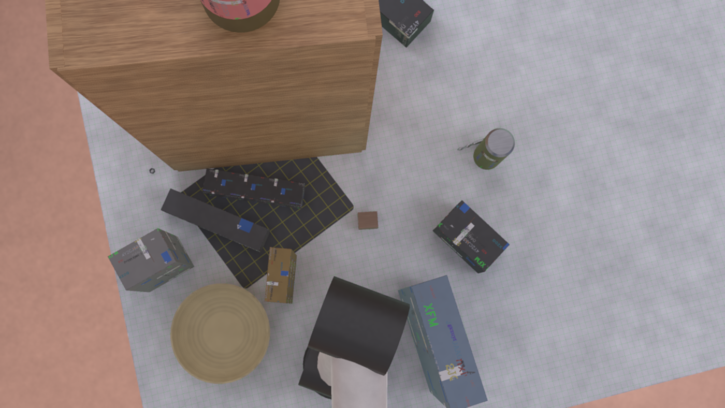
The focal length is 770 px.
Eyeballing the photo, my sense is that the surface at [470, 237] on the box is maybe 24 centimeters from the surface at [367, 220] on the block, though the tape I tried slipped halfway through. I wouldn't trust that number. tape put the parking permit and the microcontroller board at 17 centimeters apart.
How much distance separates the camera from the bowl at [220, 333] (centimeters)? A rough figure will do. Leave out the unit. 143
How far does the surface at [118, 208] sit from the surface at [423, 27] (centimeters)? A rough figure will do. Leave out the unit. 68
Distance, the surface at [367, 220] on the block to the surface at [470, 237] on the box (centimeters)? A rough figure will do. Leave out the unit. 19
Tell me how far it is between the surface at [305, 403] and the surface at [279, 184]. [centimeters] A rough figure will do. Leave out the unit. 41
